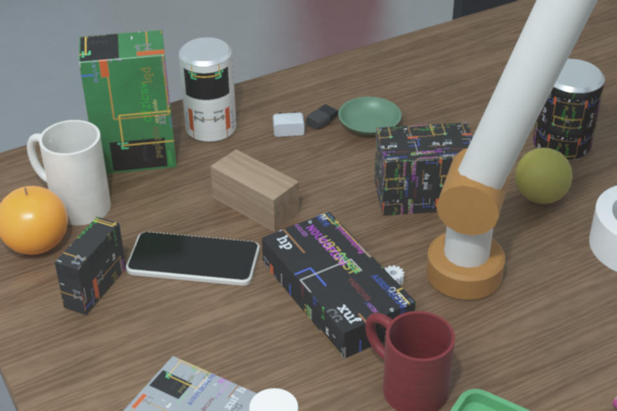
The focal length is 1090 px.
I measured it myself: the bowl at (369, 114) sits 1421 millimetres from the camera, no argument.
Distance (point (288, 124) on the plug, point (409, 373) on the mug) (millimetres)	473
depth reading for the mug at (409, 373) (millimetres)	1001
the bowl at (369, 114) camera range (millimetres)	1421
